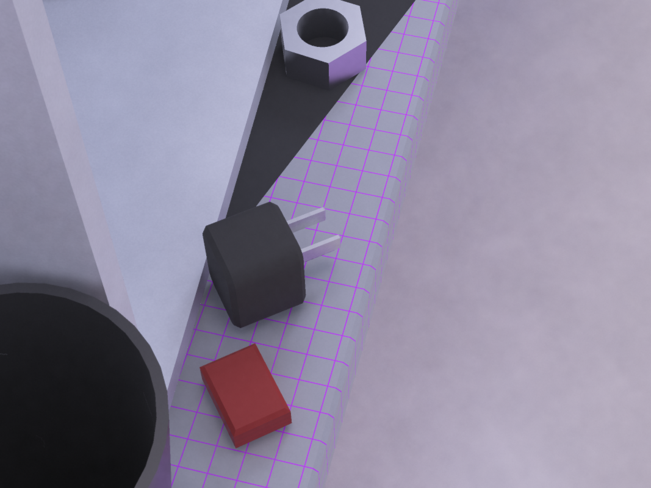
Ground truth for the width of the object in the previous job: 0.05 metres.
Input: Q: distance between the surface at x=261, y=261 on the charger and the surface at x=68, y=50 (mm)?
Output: About 142 mm, straight-line.
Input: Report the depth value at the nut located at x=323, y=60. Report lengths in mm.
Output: 503 mm, roughly.
